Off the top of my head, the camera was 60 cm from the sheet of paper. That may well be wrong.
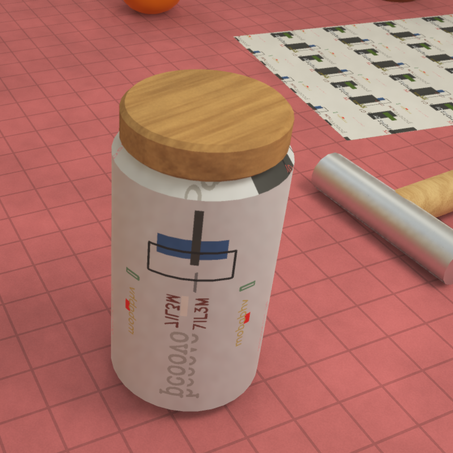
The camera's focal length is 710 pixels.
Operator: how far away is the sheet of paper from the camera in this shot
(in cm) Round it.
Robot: Along the camera's viewing axis, the sheet of paper is 63 cm out.
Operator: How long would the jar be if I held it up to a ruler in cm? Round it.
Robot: The span of the jar along its longest direction is 15 cm.
